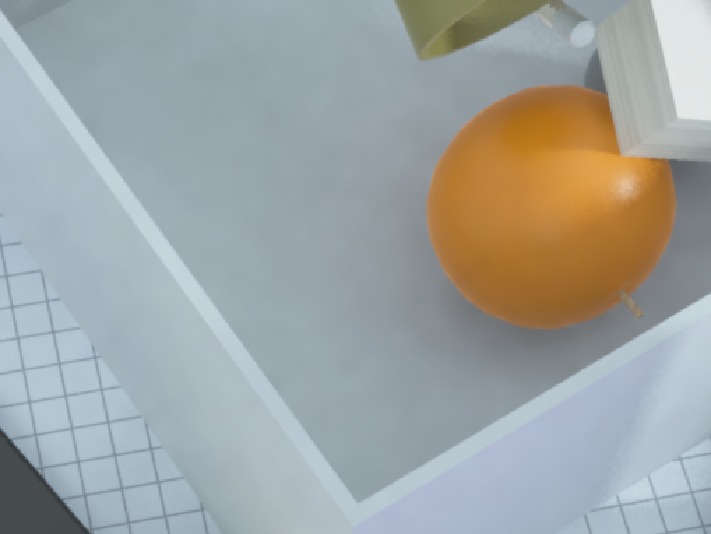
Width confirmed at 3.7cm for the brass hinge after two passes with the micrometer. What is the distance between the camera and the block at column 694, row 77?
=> 67.3cm.
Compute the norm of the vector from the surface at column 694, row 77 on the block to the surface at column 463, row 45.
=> 7.3cm.
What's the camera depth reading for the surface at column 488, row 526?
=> 65.2cm.
